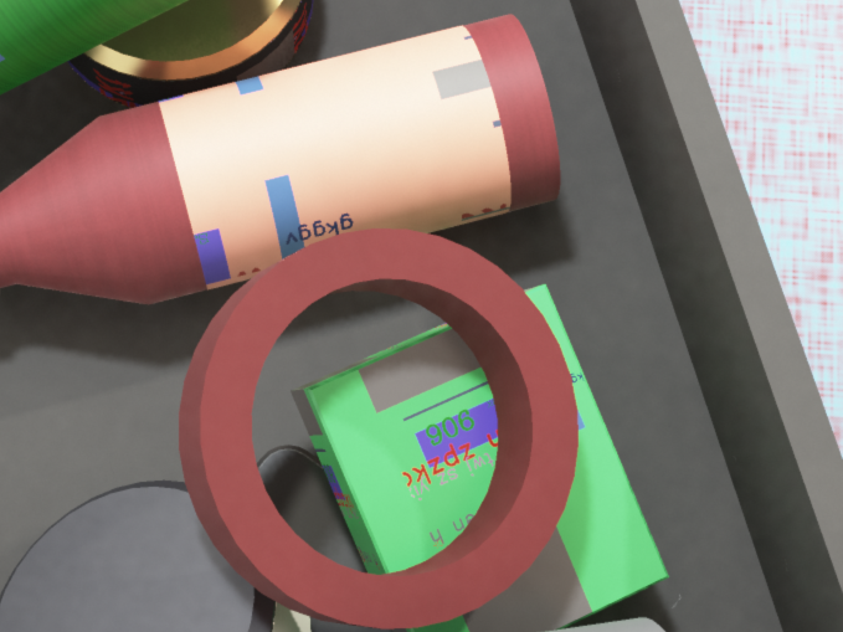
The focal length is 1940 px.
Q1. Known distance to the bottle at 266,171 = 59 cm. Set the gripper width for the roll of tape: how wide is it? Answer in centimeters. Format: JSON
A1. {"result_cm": 11.3}

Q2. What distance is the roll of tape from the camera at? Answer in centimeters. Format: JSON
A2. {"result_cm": 55.7}

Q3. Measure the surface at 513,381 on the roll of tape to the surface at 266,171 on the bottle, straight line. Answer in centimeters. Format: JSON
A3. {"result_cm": 10.2}

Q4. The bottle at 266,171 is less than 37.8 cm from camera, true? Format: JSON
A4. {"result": false}

